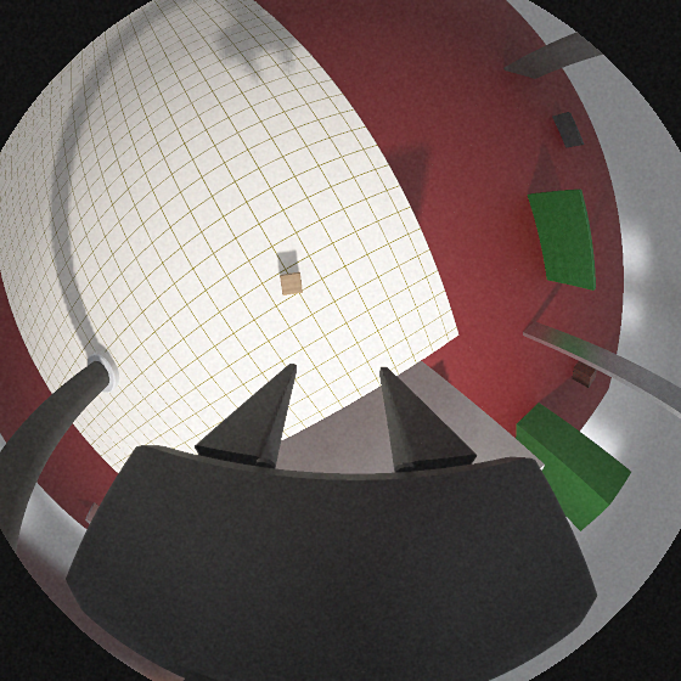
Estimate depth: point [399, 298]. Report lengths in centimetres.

42.5 cm

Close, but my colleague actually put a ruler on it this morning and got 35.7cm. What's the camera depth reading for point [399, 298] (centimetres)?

35.7 cm

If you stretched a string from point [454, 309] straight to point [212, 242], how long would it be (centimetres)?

102.1 cm

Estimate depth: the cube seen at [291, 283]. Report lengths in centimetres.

29.2 cm

